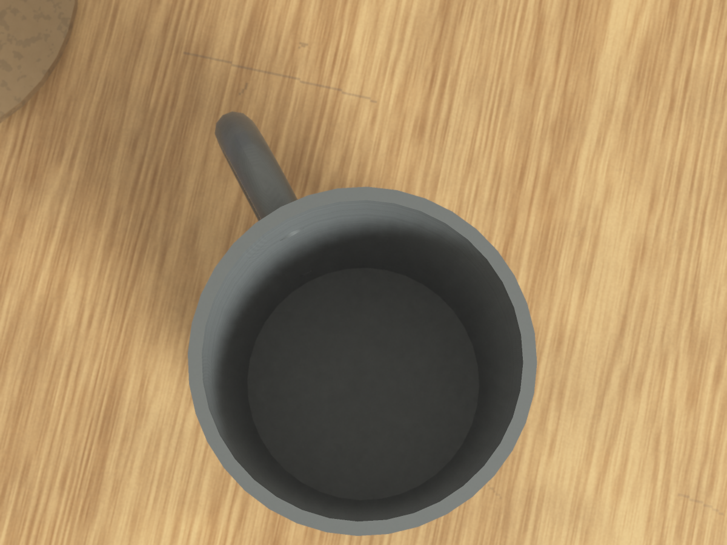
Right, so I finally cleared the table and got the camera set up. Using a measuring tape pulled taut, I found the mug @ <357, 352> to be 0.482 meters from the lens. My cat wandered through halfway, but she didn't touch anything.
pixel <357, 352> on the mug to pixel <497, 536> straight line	0.087 meters
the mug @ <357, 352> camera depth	0.482 meters
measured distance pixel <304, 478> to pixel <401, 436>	0.04 meters
